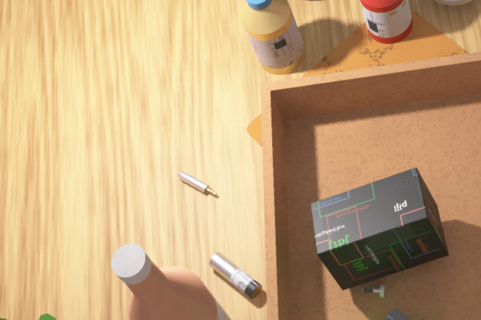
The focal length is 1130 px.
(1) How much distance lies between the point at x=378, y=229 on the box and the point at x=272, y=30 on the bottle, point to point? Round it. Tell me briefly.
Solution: About 11 inches.
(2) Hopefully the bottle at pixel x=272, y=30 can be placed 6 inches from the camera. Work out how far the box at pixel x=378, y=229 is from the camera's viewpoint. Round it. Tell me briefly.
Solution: Maybe 45 inches.
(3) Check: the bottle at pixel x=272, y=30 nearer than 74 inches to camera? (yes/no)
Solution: yes
